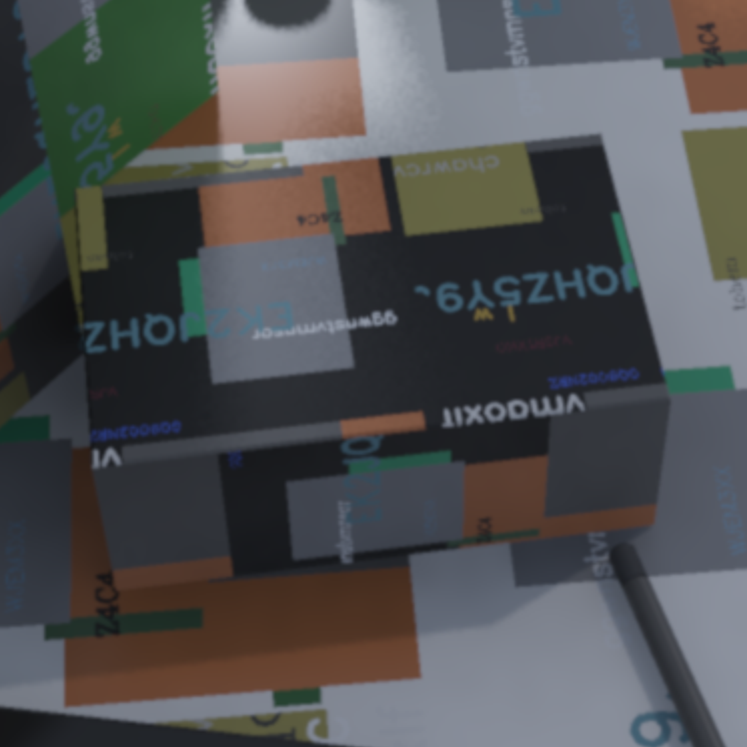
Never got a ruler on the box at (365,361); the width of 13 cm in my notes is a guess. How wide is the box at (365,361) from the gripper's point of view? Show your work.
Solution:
Distance ≈ 63.9 cm
Edges: (87, 390), (649, 322)
Span in the image = √((649 - 87)² + (390 - 322)²) = 566 px
Focal length ≈ 2290 px
Real span = distance · span in the image / focal length = 63.9 · 566 / 2290 = 15.8 cm
